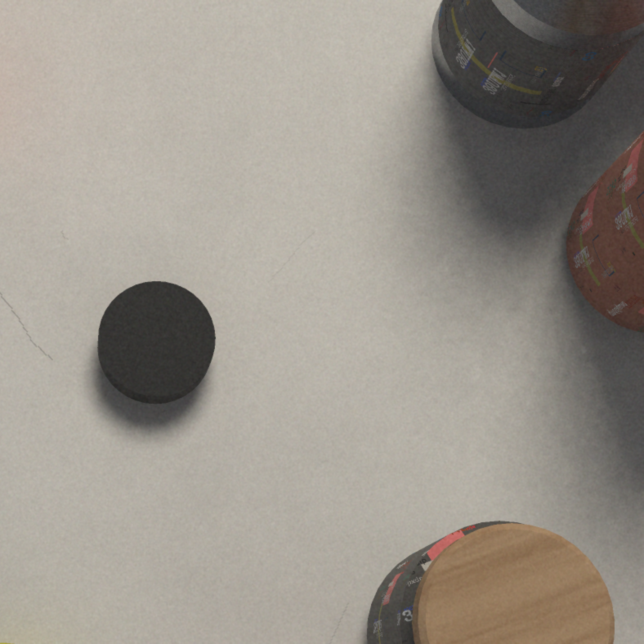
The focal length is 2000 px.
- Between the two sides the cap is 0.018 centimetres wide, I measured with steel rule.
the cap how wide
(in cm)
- That 0.018 centimetres doesn't fit this picture. I'd estimate 4.2 centimetres.
